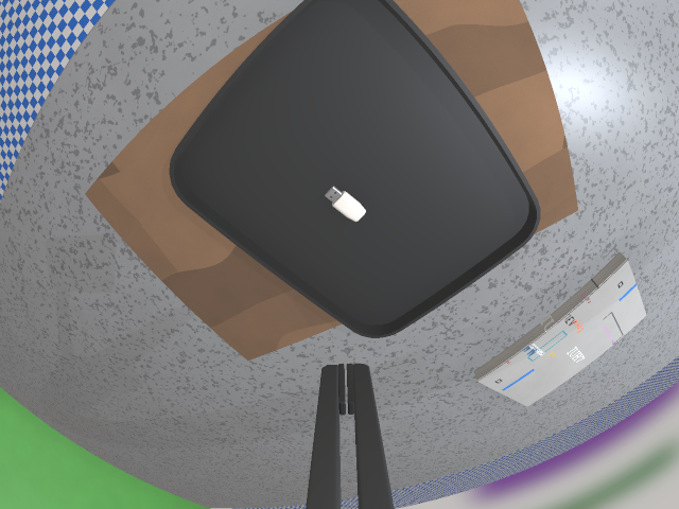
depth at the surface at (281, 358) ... 29 cm
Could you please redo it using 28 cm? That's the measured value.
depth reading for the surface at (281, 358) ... 28 cm
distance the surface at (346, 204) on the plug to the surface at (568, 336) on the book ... 26 cm
